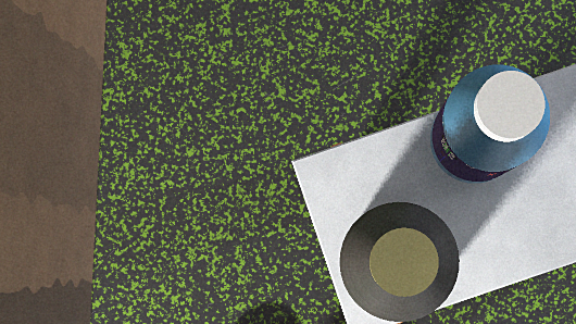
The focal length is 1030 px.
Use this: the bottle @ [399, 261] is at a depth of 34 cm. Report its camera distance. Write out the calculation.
Distance from the camera = 34.0 cm (your figure)
So the depth is 34.0 cm.
